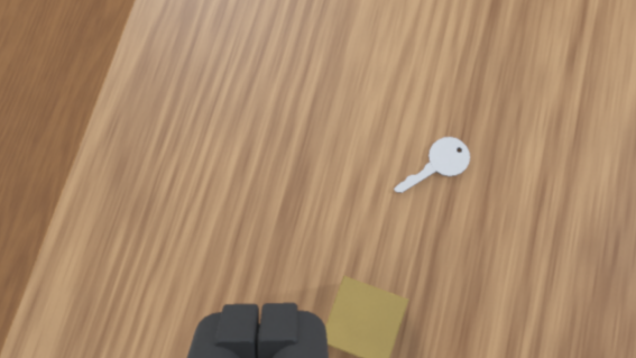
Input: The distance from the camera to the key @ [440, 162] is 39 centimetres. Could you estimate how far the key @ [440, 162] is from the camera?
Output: 39 centimetres.
